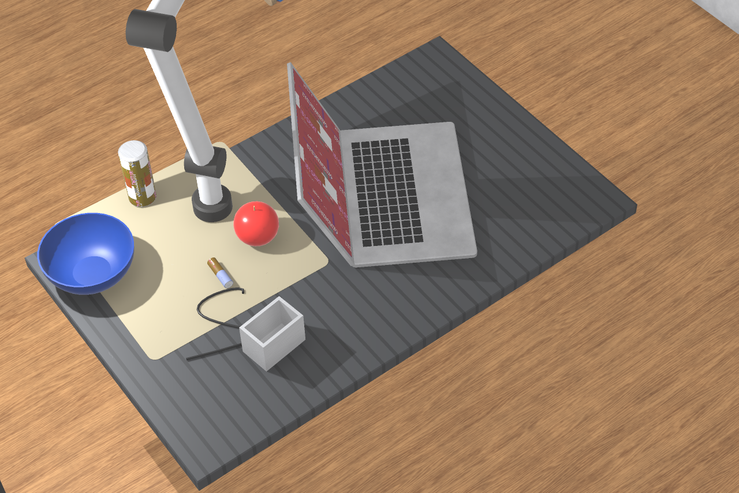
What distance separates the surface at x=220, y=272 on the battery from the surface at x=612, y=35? Roughly 1.77 metres.
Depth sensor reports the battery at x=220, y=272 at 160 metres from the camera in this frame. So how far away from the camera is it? That 160 metres doesn't fit this picture. I'd estimate 2.52 metres.
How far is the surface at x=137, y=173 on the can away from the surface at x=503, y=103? Roughly 0.75 metres.
